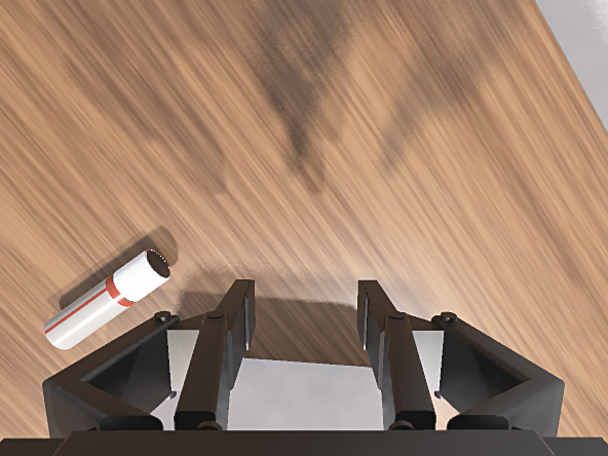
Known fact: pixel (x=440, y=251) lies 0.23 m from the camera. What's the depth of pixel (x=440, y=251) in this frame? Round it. 0.23 m
